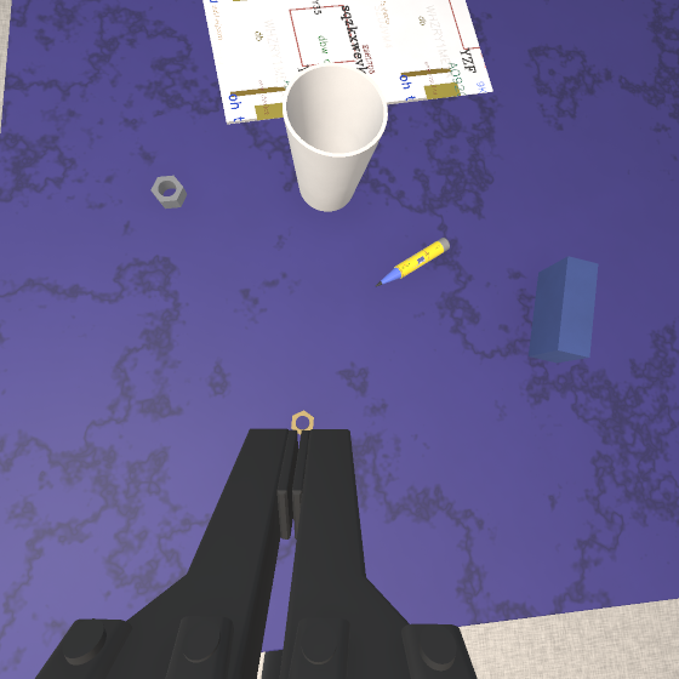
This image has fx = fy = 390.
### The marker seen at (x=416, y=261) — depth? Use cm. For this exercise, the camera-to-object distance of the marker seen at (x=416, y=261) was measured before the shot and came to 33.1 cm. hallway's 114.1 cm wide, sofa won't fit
33.1 centimeters

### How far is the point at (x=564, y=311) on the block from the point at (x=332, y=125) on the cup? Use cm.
~23.6 centimeters

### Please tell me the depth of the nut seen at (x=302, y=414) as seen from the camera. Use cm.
~30.3 centimeters

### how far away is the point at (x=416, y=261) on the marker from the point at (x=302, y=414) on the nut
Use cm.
~16 centimeters

